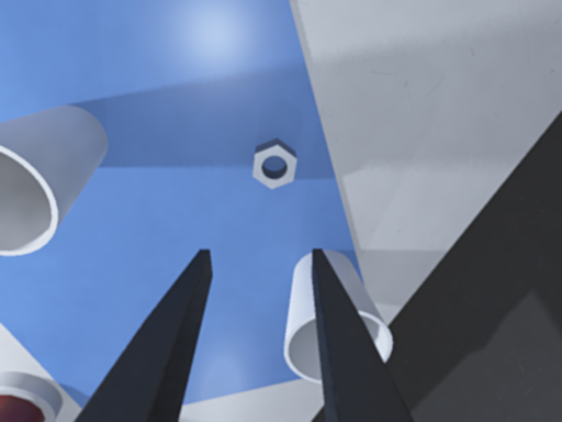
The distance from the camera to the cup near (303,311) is 28.4 cm.
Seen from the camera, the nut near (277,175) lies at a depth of 30.6 cm.
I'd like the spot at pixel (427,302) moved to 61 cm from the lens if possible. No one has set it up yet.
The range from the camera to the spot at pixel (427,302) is 62.4 cm.
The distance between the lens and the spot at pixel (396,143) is 30.6 cm.
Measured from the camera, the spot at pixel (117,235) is 34.1 cm away.
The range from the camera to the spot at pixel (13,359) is 41.8 cm.
